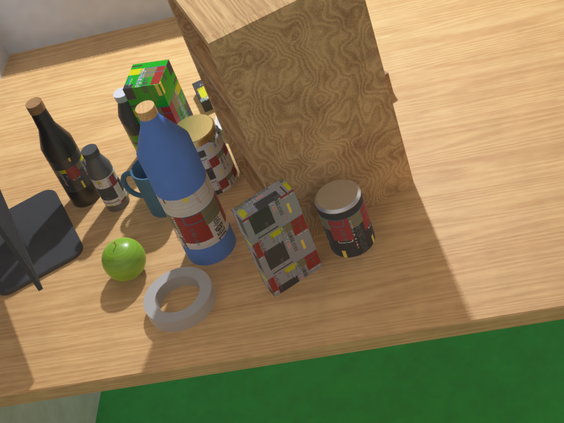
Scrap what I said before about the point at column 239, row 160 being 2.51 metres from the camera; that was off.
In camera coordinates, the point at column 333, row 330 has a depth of 1.54 metres.
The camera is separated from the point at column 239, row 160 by 1.83 metres.
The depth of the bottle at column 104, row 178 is 1.82 metres.
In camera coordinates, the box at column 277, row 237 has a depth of 1.55 metres.
